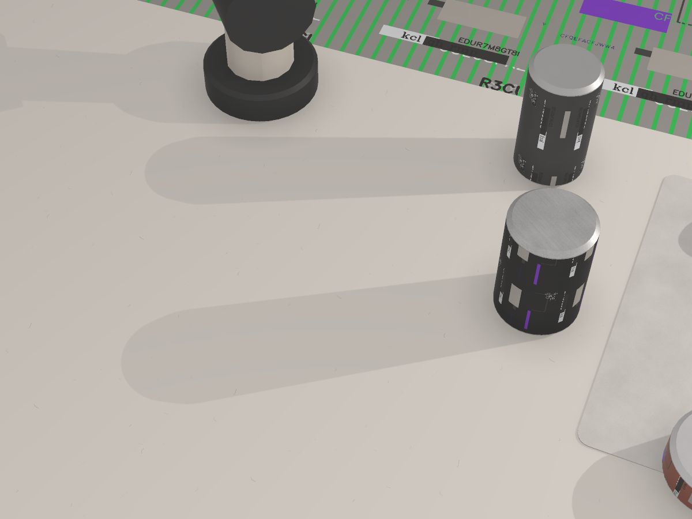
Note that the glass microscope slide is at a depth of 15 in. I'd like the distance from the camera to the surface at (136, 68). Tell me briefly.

Its depth is about 48 in.

